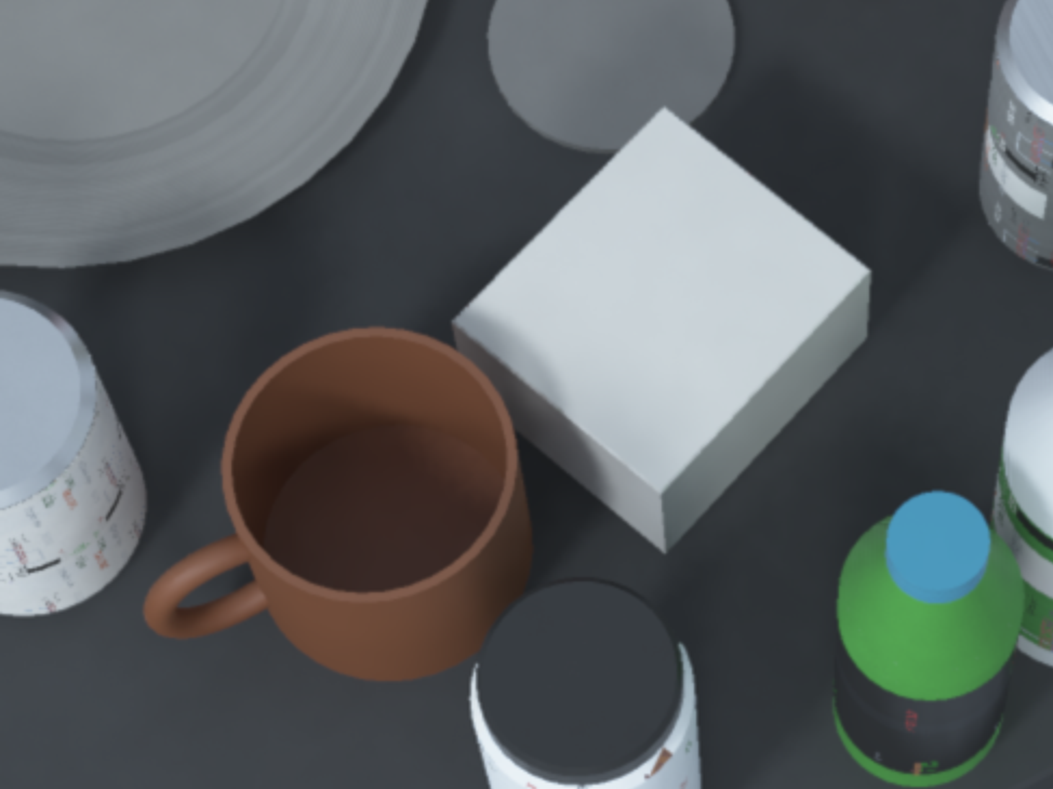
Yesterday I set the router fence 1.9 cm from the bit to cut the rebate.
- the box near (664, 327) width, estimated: 11.6 cm
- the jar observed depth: 111.3 cm
